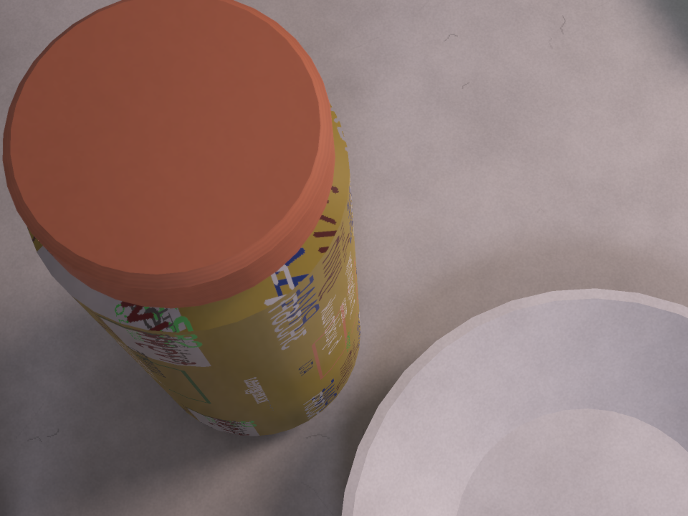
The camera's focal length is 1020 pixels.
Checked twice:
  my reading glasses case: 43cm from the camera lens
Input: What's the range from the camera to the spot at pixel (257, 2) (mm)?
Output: 350 millimeters
